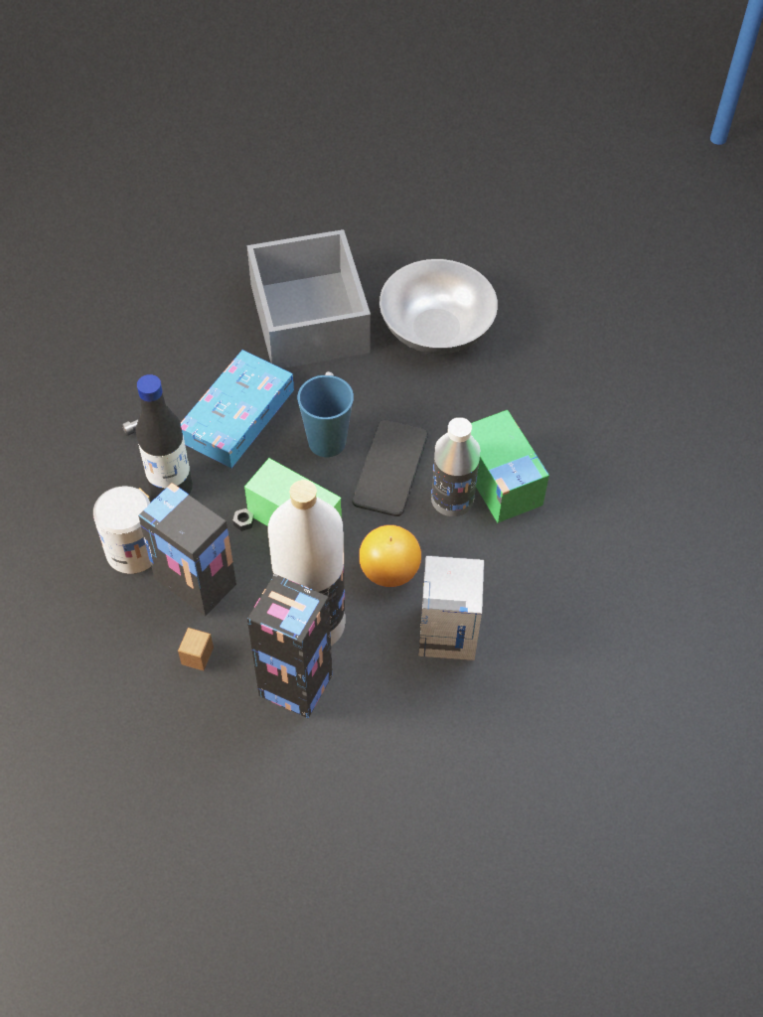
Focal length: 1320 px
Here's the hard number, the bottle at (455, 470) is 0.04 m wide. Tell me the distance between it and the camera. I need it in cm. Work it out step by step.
True span ≈ 4.0 cm (as stated)
Opposite edges: (434, 465), (477, 468)
Span in pixels = √((477 − 434)² + (468 − 465)²) = 43 px
Depth = focal length × true span ÷ span in pixels = 1320 × 4.0 ÷ 43 = 122.8 cm
